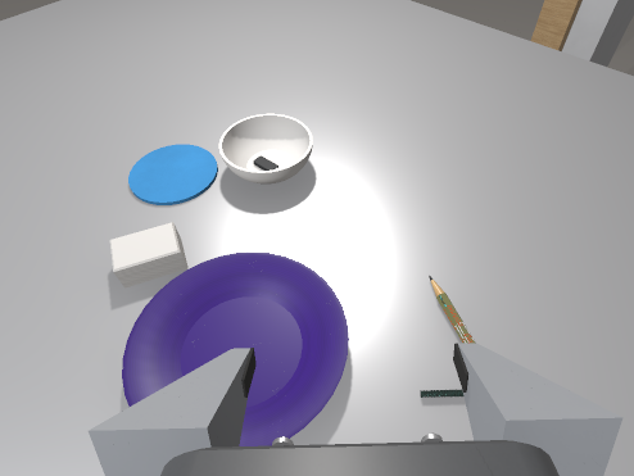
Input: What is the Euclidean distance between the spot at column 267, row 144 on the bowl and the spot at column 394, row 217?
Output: 16 centimeters
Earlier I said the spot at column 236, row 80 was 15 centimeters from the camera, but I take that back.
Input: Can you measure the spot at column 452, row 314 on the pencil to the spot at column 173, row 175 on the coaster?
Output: 30 centimeters
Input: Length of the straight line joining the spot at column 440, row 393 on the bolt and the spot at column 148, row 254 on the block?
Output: 24 centimeters
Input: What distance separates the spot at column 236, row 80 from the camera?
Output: 56 centimeters
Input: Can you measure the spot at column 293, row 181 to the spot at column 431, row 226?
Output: 14 centimeters
